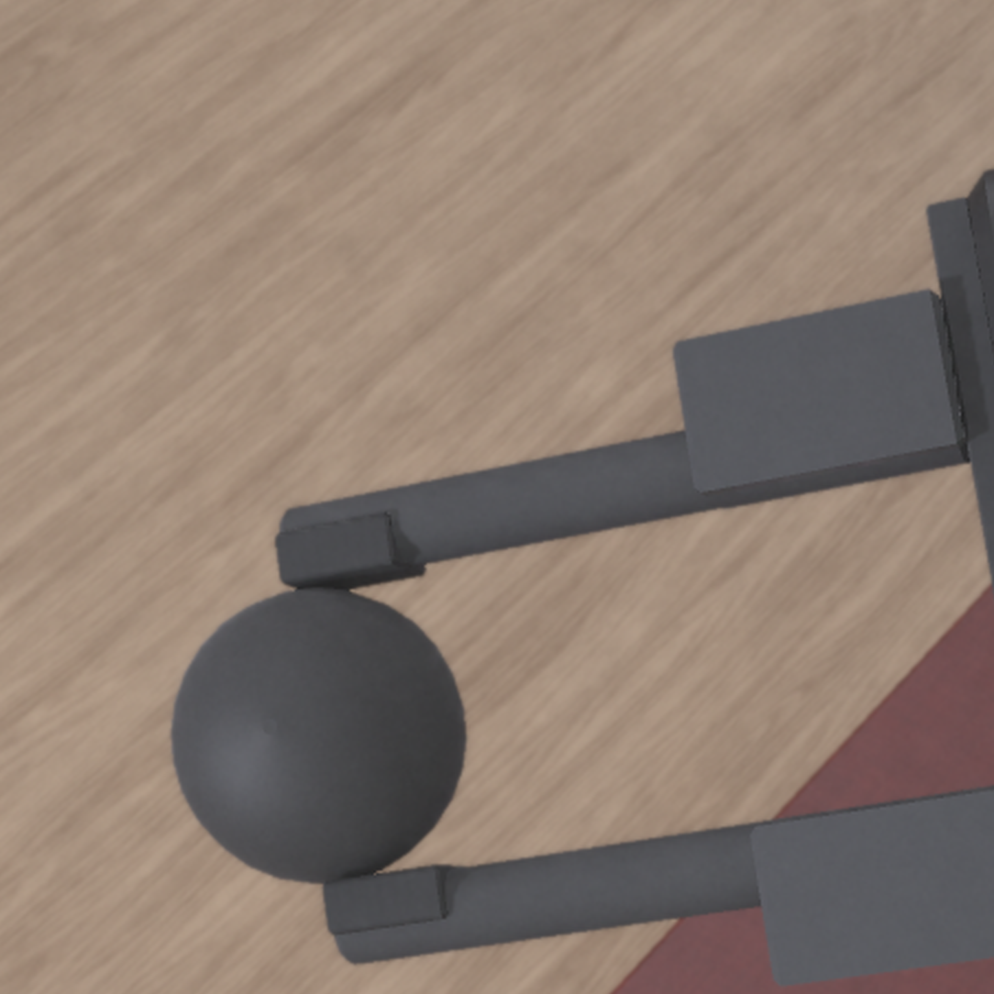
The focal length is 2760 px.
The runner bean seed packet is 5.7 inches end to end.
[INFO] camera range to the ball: 14.9 inches
